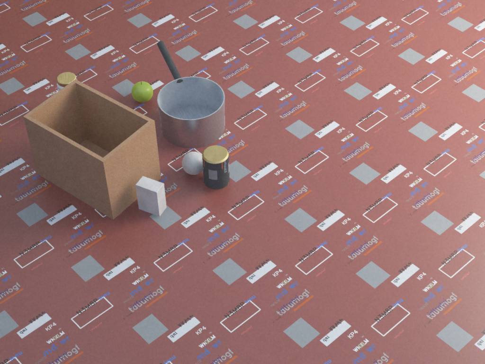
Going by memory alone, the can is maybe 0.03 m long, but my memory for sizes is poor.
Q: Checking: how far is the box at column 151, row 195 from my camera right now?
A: Roughly 2.39 m
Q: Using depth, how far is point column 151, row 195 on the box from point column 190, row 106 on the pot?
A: Roughly 0.47 m
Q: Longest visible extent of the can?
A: Roughly 0.12 m
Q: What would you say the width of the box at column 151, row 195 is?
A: Roughly 0.08 m
